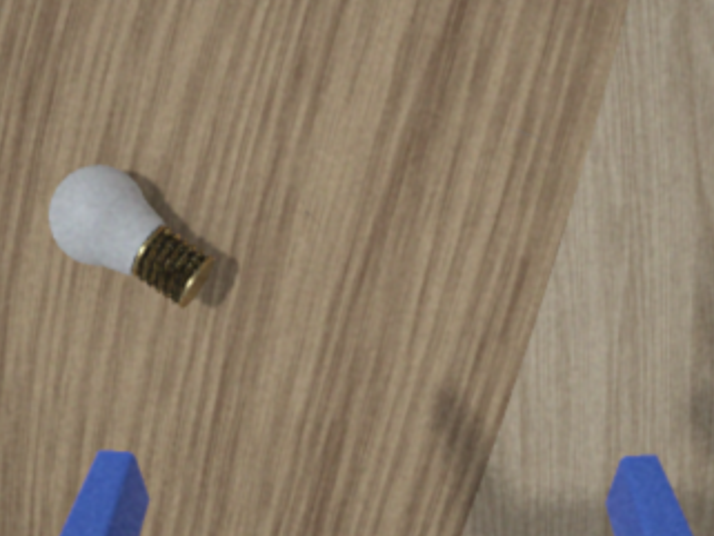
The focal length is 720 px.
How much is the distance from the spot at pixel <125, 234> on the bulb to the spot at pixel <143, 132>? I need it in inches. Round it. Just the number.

2

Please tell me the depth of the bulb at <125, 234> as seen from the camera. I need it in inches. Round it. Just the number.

11

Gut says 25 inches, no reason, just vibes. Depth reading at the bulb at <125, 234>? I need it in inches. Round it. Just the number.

11

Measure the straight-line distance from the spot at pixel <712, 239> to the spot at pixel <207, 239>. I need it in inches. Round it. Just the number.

9

